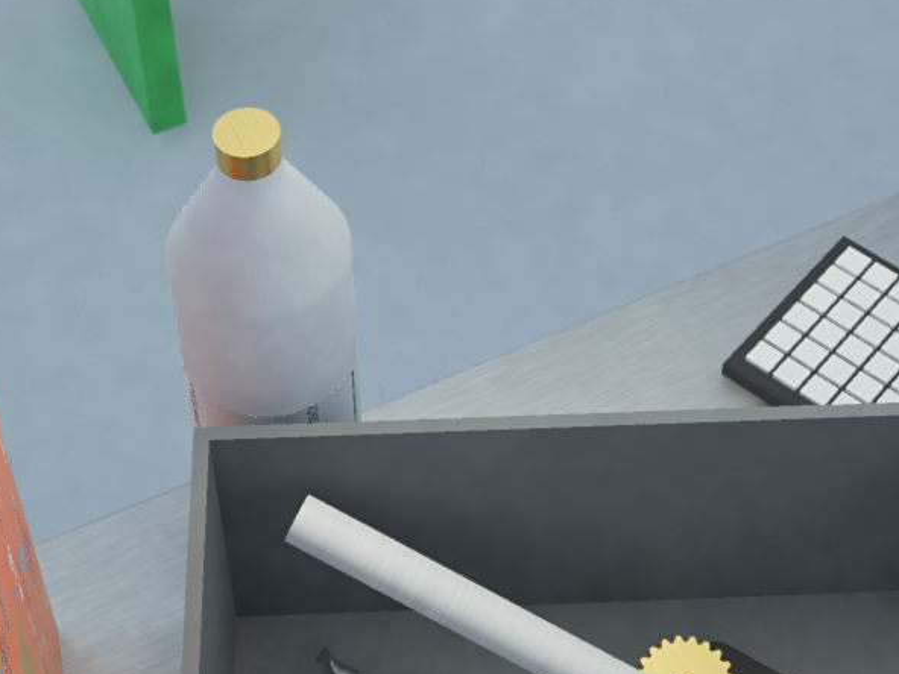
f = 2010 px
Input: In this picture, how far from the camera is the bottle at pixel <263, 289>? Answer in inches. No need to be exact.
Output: 36 inches
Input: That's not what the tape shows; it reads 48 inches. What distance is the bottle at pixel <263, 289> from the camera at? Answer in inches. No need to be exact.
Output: 48 inches
